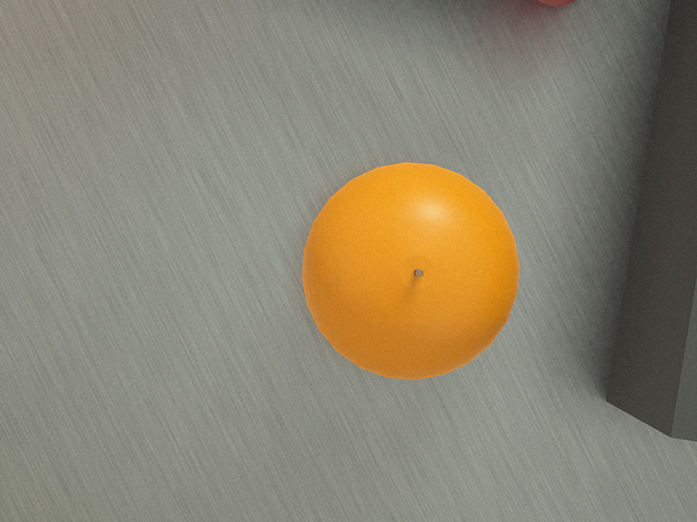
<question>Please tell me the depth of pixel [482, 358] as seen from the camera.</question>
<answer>About 37.3 cm.</answer>
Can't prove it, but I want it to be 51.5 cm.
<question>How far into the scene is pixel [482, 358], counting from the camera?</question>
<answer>About 37.3 cm.</answer>
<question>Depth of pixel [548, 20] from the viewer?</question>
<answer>About 37.3 cm.</answer>
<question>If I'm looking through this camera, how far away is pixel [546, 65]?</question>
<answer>About 37.3 cm.</answer>
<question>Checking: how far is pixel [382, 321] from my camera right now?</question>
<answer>About 30.4 cm.</answer>
